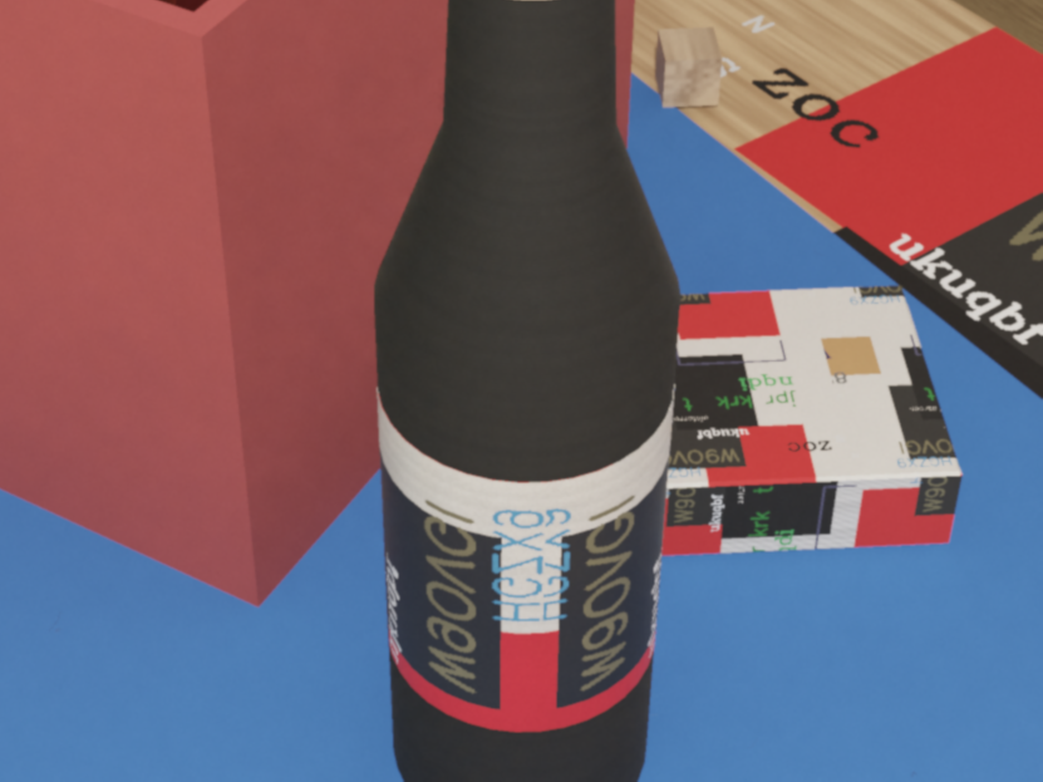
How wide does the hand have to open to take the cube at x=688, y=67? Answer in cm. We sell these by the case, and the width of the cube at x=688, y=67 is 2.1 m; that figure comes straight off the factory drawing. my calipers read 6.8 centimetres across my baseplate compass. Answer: 2.1 m can't be right. It looks like about 2.1 centimetres.
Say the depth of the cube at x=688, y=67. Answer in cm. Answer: Roughly 70.4 centimetres.
